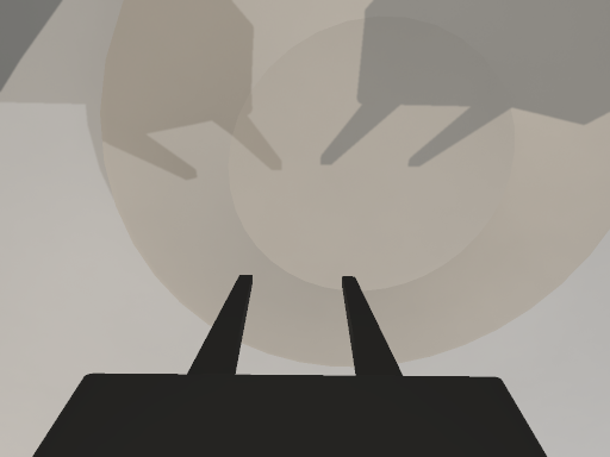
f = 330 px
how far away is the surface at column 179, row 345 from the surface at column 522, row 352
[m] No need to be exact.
approx 0.26 m
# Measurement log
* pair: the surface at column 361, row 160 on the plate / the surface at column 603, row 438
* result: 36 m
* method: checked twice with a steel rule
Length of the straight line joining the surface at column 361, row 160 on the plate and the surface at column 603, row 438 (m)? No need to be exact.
That 36 m doesn't fit this picture. I'd estimate 0.37 m.
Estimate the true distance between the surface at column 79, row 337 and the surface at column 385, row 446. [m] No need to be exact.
I get 0.25 m.
